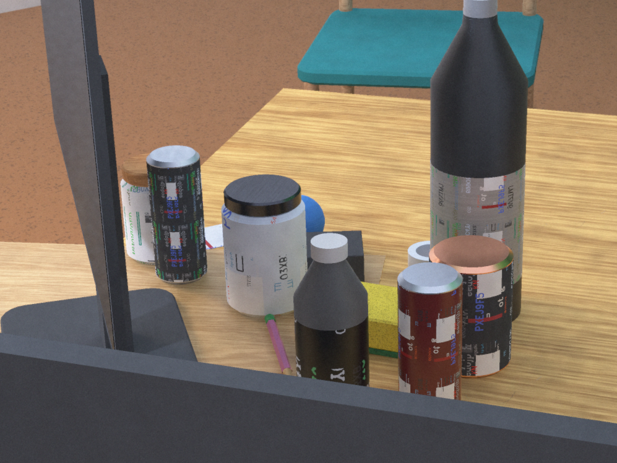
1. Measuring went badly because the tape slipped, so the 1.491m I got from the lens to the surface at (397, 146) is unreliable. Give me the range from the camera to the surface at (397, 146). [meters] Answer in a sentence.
It's 1.811m away.
